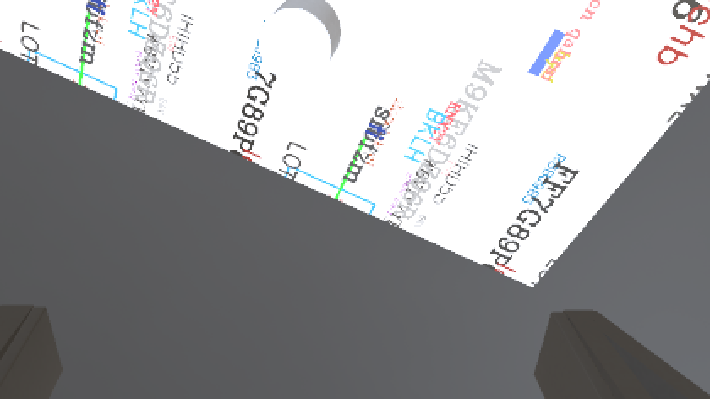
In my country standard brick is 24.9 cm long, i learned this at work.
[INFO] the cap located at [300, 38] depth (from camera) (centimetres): 16.6
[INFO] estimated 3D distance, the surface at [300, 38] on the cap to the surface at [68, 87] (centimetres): 12.8
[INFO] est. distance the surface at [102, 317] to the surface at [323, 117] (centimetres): 19.5
